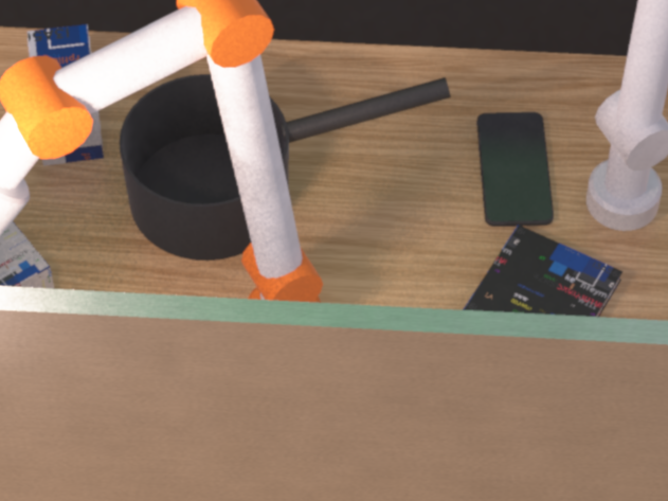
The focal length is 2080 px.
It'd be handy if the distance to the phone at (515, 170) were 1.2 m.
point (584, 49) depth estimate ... 2.8 m
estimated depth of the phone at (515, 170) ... 2.2 m
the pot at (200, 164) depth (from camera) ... 2.2 m
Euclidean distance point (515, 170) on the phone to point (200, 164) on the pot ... 0.3 m
